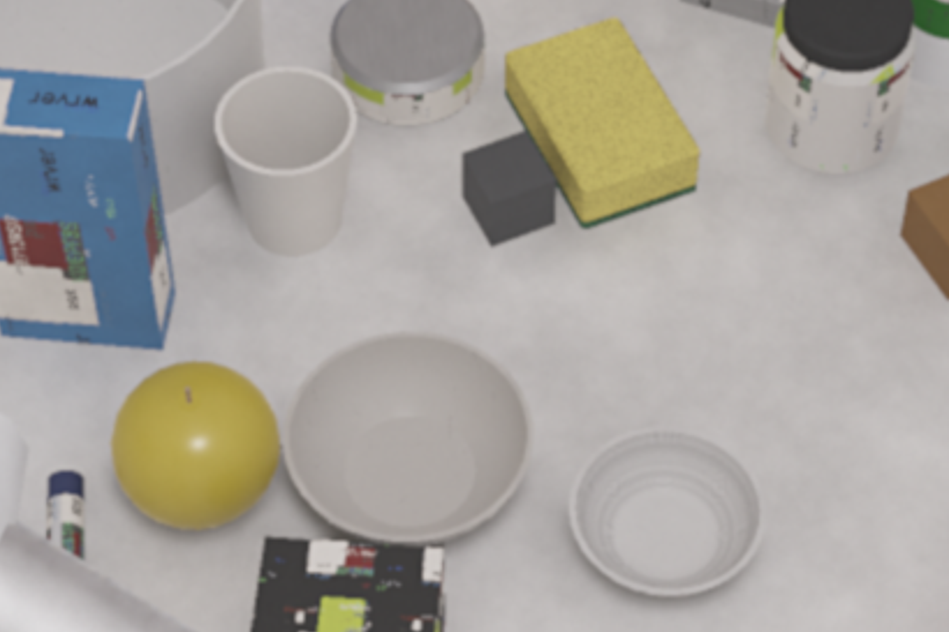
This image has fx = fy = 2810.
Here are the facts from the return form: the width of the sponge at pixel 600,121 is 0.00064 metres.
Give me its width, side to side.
That 0.00064 metres doesn't fit this picture. I'd estimate 0.07 metres.

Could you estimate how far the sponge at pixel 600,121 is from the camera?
About 1.5 metres.

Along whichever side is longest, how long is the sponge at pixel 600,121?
About 0.11 metres.

